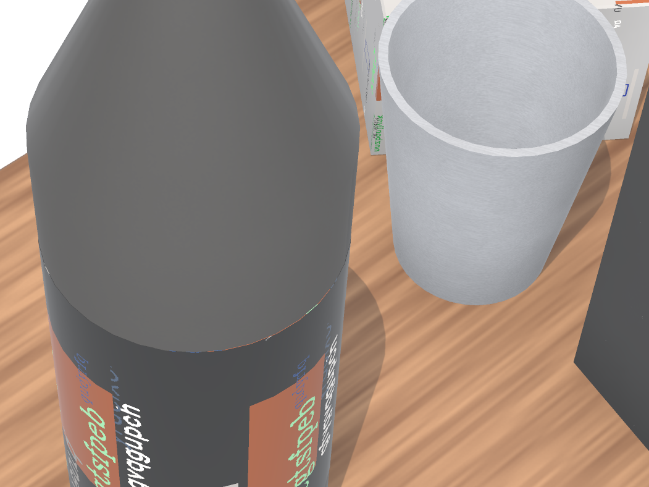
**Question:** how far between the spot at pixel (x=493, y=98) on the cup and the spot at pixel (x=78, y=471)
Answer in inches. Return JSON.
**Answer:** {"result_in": 7.8}

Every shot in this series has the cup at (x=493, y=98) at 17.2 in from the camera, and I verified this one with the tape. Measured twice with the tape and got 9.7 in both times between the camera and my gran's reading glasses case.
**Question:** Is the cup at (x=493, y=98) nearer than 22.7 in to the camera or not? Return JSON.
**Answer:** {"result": true}

